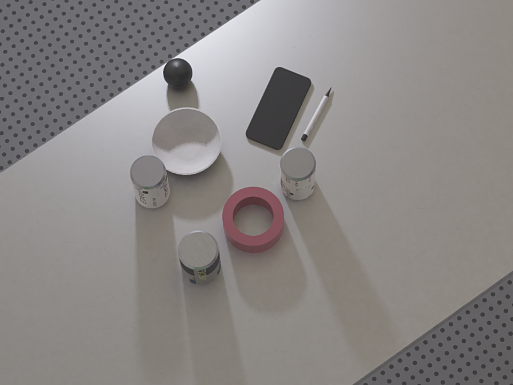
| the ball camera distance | 3.59 m |
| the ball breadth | 0.06 m |
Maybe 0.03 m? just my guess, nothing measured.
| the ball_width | 0.06 m |
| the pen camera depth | 3.6 m |
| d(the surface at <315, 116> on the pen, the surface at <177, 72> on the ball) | 0.27 m |
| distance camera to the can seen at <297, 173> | 3.45 m |
